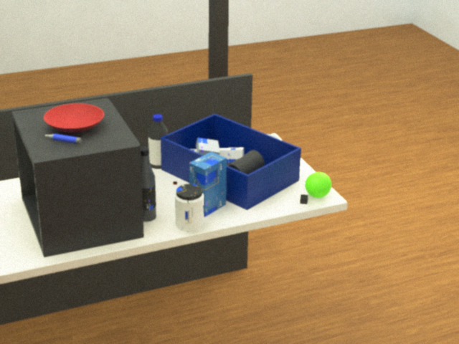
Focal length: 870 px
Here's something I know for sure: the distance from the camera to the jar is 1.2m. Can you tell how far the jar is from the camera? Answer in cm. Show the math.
Distance from the camera = 120.0 cm (as stated)
No estimate is needed, so the answer is 120.0 cm.
